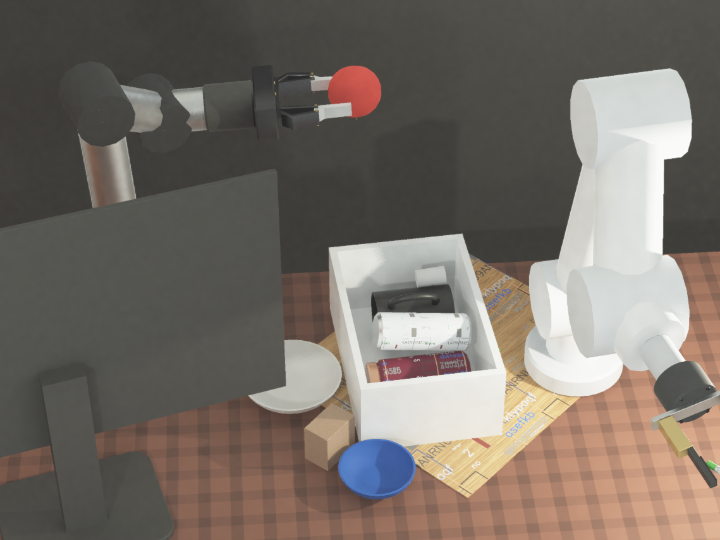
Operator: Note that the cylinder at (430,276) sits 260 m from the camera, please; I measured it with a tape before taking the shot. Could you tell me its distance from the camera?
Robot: That 260 m doesn't fit this picture. I'd estimate 259 centimeters.
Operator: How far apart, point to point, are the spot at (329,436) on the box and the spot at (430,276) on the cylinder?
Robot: Looks like 32 centimeters.
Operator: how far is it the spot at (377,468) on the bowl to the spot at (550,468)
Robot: They're about 24 centimeters apart.
